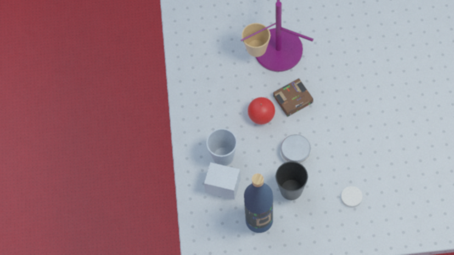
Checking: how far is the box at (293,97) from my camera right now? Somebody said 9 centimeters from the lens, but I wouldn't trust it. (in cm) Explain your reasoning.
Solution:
Actual span ≈ 9.2 cm
Edge pixels: (279, 105), (307, 89)
Apparent span = sqrt((307 - 279)^2 + (105 - 89)^2) = 32 px
Focal length ≈ 1170 px
Depth = focal length * actual span / apparent span = 1170 * 9.2 / 32 = 336.4 cm
